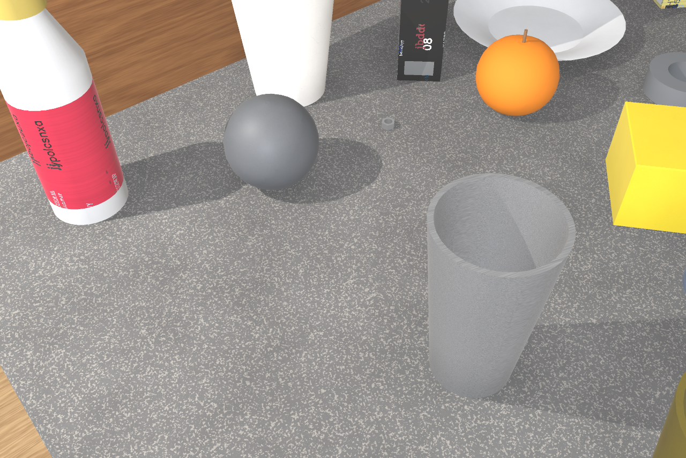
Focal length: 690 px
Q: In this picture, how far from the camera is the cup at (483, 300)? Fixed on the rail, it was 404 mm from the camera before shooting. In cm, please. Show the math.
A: Distance = 40.4 cm (given)
So the depth is 40.4 cm.
